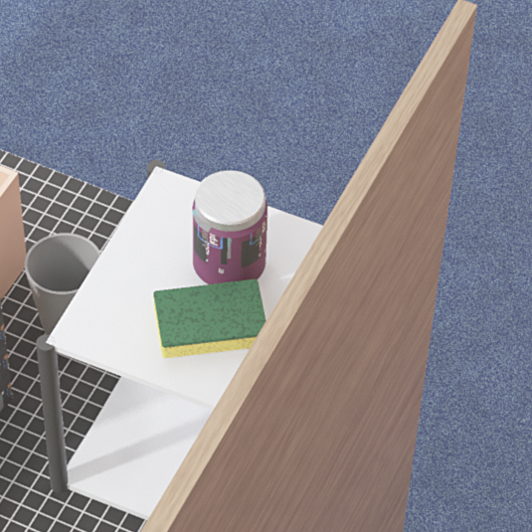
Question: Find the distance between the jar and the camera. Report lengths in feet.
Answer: 7 ft.

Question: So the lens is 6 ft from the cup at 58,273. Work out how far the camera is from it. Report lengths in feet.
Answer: 6 ft.

